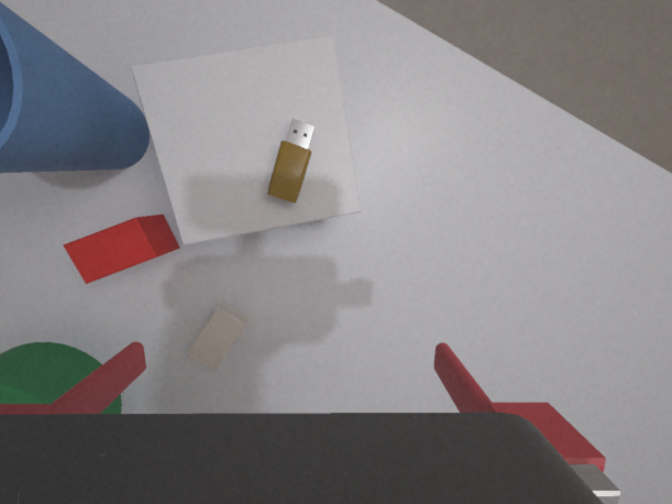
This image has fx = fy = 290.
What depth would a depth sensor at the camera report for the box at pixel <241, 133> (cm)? 15.2 centimeters
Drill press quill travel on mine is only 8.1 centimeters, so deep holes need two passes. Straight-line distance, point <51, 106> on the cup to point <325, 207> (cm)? 12.3 centimeters
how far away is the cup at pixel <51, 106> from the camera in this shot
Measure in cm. 11.8 centimeters
